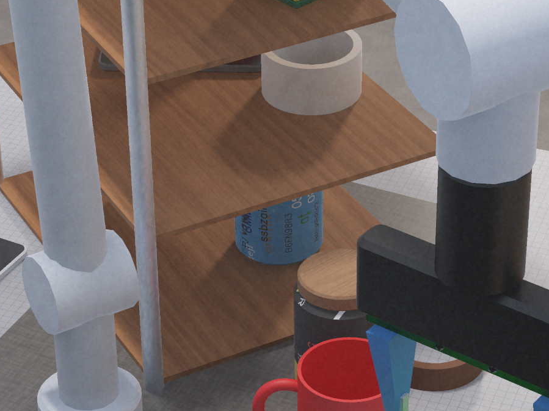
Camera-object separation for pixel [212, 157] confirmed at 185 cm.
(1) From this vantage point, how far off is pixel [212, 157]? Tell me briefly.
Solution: According to the information above, 185 cm.
